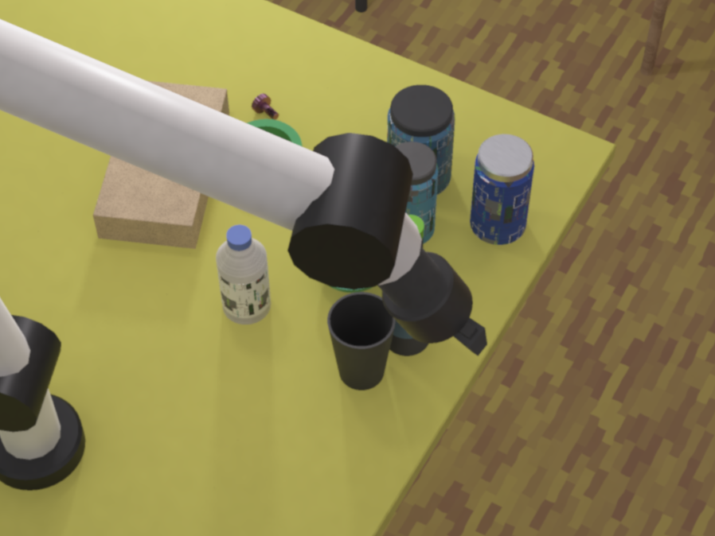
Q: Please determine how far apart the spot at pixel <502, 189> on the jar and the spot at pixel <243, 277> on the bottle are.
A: ~34 centimetres
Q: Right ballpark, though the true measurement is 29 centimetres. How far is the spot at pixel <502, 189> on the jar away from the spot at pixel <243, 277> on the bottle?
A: 29 centimetres
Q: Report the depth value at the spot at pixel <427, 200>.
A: ~166 centimetres
